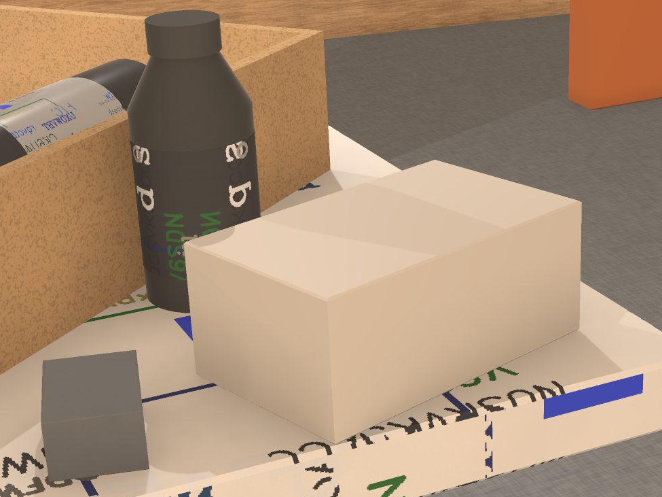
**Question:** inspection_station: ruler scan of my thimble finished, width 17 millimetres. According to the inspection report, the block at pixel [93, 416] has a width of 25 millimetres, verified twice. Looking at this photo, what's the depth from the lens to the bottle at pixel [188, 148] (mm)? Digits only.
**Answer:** 445

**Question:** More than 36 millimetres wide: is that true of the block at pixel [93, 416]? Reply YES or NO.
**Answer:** NO

